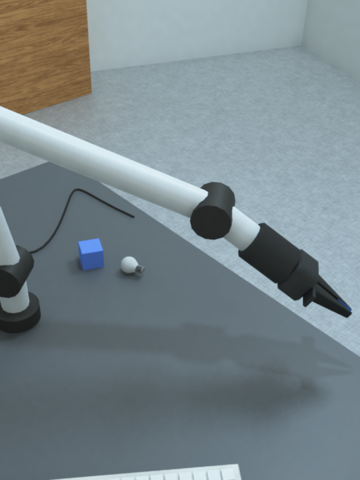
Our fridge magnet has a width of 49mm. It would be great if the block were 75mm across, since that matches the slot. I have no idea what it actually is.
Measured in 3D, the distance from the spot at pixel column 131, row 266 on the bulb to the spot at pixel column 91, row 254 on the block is 80mm.
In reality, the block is 44mm wide.
